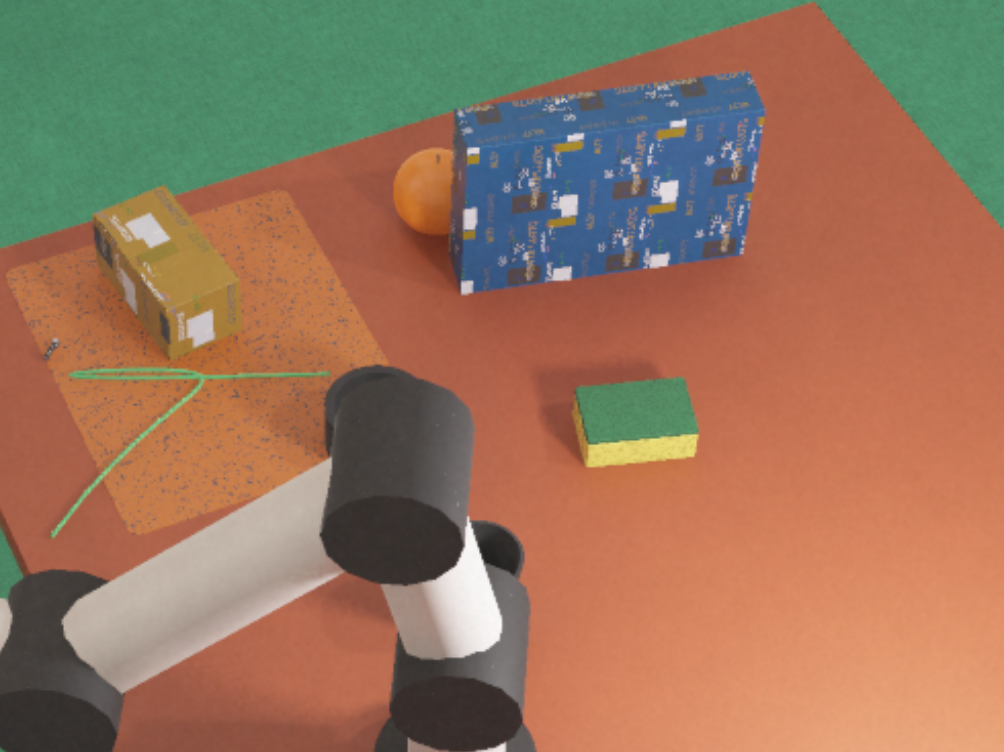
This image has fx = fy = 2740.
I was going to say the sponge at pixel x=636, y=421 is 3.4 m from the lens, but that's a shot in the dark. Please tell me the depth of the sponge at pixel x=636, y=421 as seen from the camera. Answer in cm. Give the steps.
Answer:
True span ≈ 7.2 cm
Opposite edges: (631, 381), (639, 461)
Apparent span = √((639 - 631)² + (461 - 381)²) = 80 px
Depth = focal length · true span / apparent span = 2740 · 7.2 / 80 = 246.6 cm
